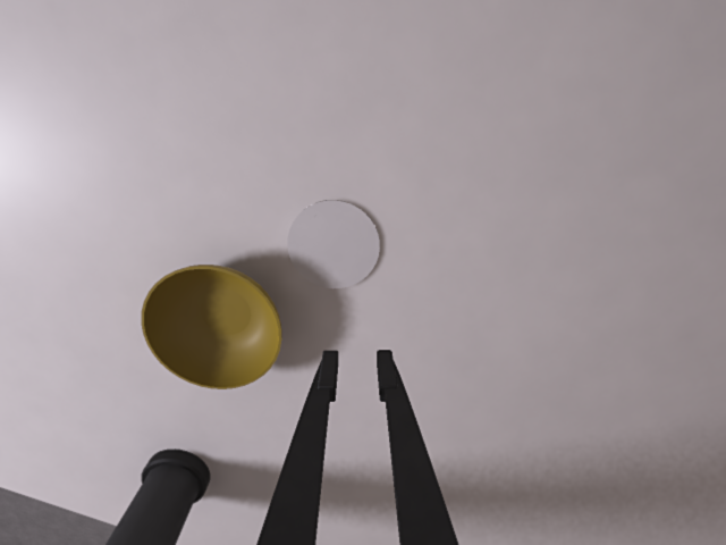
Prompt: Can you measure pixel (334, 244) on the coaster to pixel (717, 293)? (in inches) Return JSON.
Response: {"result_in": 17.3}

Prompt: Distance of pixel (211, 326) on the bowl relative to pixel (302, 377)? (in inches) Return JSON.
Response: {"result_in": 5}

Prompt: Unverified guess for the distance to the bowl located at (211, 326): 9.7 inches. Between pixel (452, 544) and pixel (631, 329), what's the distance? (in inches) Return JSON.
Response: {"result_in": 18.9}

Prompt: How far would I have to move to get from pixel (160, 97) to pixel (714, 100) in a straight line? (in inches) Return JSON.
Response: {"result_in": 21}

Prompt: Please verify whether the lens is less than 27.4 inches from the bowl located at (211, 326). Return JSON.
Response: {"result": true}

